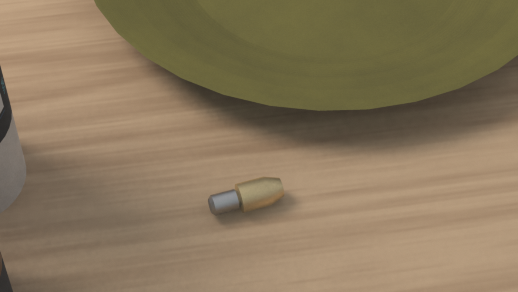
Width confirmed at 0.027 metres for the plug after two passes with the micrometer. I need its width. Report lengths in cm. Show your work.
Physical size ≈ 2.7 cm, as given
So the width is 2.7 cm.
